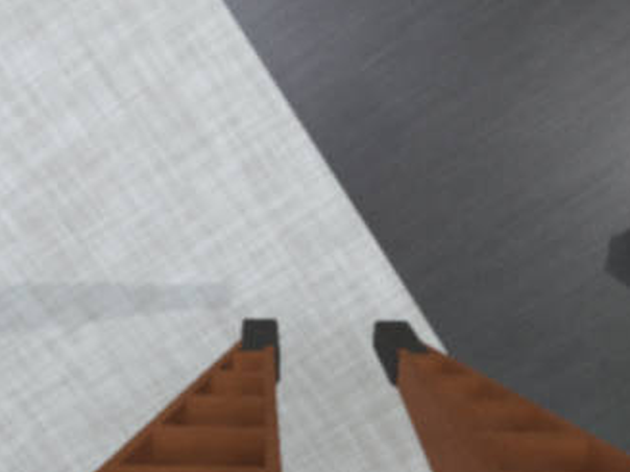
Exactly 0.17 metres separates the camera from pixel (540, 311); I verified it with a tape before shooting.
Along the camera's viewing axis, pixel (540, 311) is 0.17 metres out.
